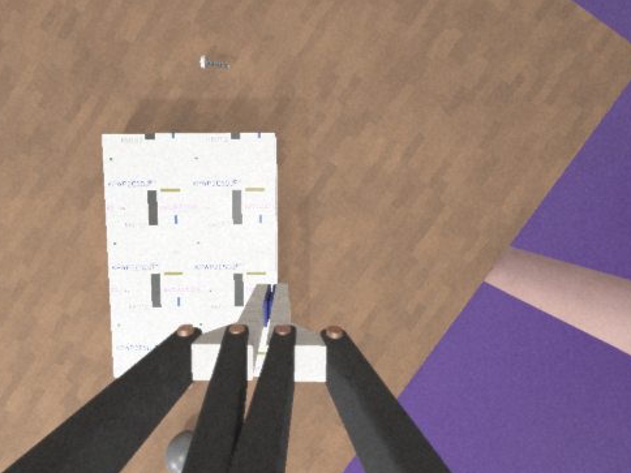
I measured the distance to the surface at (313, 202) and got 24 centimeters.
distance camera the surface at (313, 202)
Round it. 24 centimeters.
